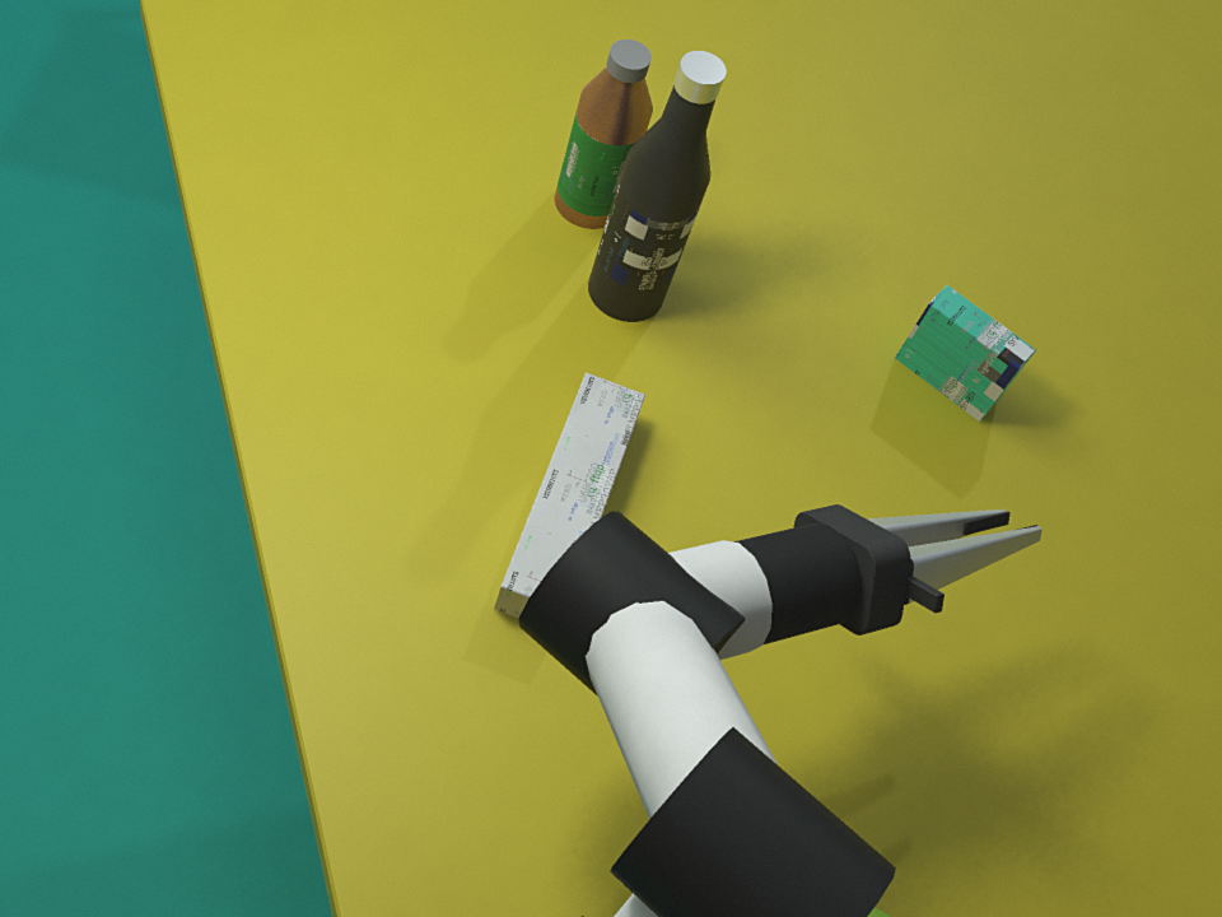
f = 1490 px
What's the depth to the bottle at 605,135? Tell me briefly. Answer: It's about 108.6 centimeters away.
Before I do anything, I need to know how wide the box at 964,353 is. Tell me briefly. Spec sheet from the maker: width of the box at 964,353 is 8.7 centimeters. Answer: I'll go with the given 8.7 centimeters.
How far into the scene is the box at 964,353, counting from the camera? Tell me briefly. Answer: 117.5 centimeters from the camera.
